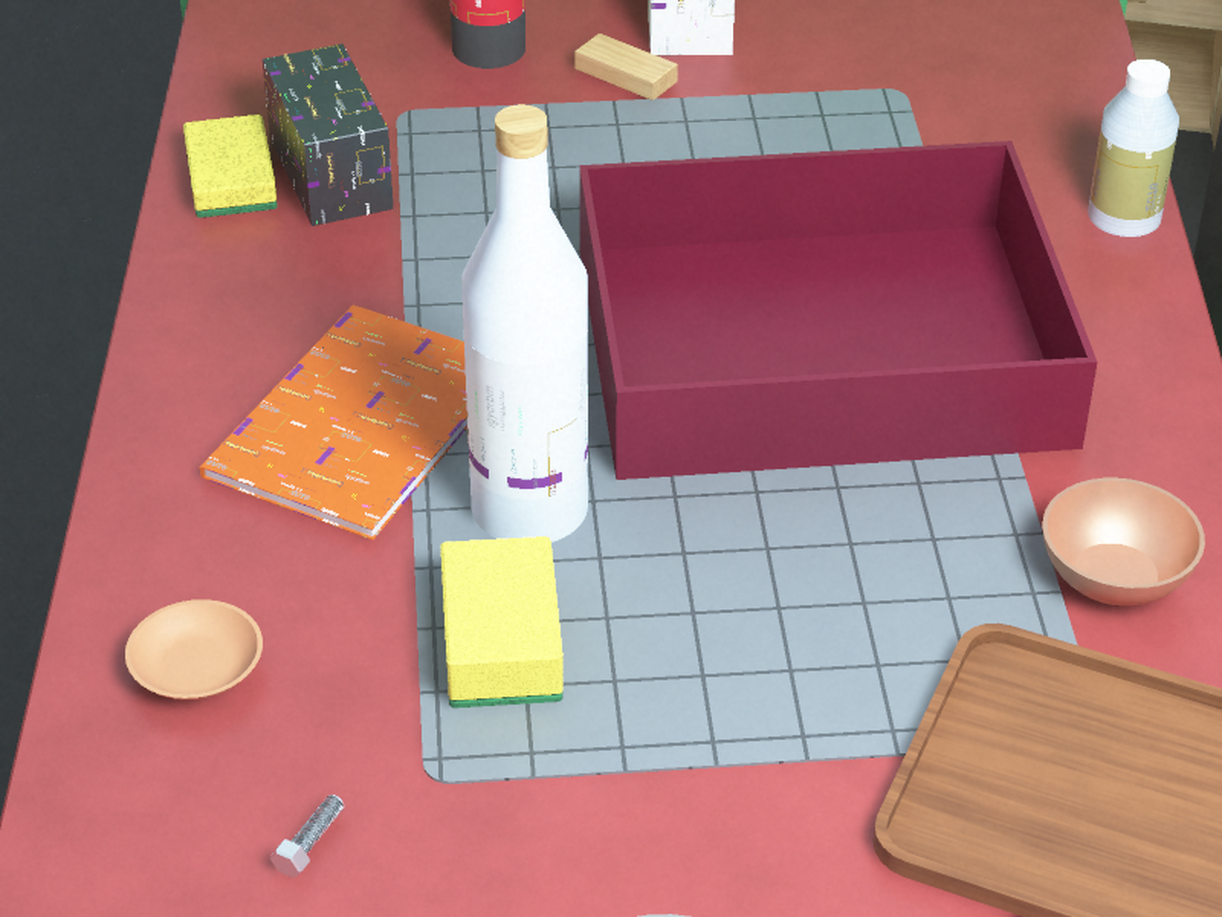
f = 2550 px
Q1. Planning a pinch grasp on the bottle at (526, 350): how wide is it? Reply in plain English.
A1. Somewhere near 0.07 m.

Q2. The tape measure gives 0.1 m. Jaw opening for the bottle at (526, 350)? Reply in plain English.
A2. 0.1 m wide.

